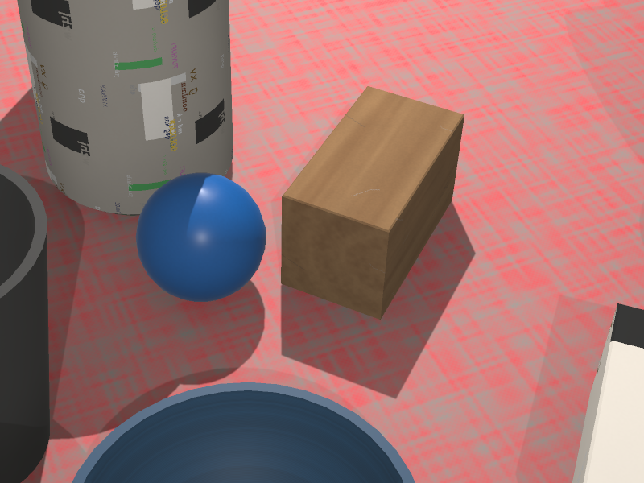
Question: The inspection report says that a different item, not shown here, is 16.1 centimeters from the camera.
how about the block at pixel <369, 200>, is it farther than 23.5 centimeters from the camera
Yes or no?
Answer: Yes

